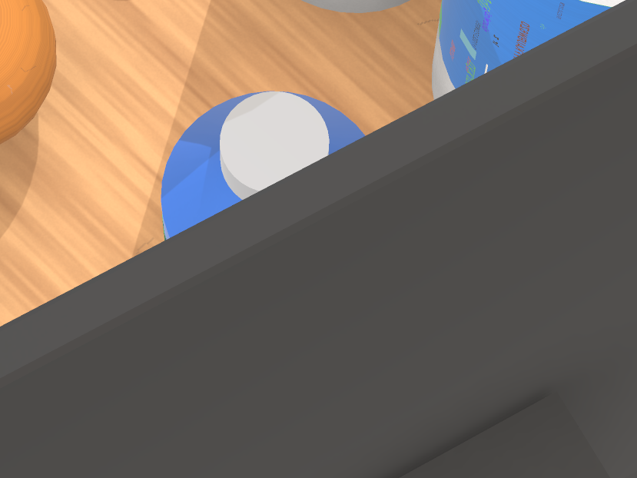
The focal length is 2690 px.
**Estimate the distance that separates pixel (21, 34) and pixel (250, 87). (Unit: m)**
0.088

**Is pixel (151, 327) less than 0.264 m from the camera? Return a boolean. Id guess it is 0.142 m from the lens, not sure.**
false

